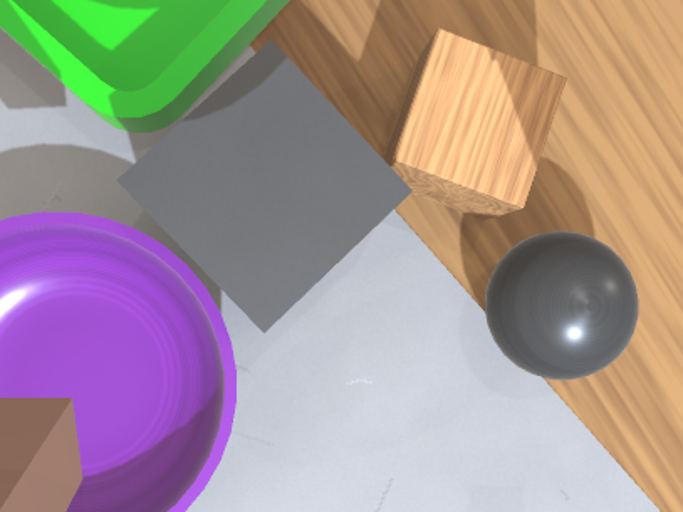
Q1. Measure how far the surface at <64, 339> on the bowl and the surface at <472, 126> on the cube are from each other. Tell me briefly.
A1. Just about 0.121 m.

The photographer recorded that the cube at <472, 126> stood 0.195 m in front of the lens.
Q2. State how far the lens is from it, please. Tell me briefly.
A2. According to the information above, 0.195 m.

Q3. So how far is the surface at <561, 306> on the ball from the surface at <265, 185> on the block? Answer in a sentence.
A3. I get 0.077 m.

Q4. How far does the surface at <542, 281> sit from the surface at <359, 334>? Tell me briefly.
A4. Straight line: 0.057 m.

